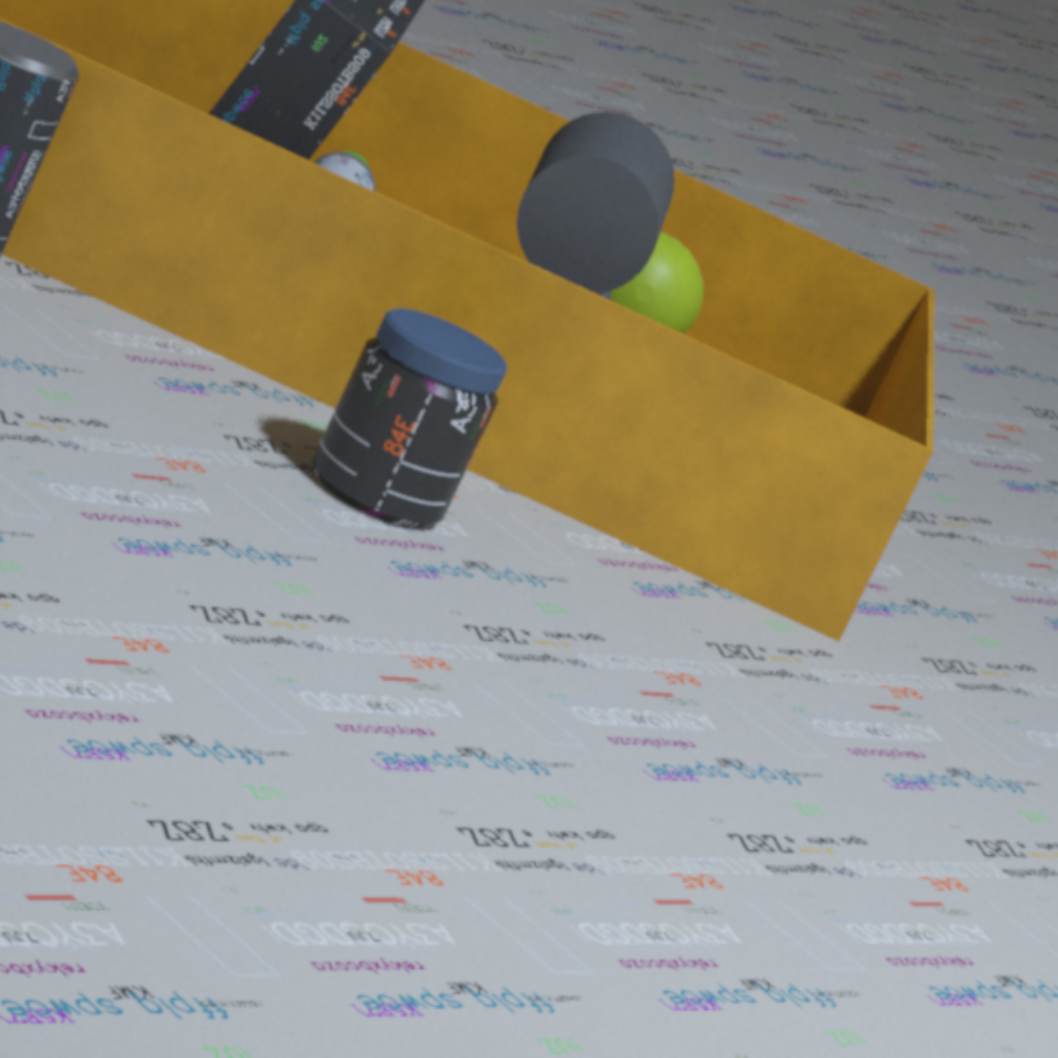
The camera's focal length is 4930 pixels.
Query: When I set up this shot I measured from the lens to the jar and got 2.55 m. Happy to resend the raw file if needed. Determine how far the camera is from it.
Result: 2.55 m
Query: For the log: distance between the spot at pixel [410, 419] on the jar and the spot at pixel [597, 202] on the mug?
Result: 0.23 m
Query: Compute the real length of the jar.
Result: 0.11 m
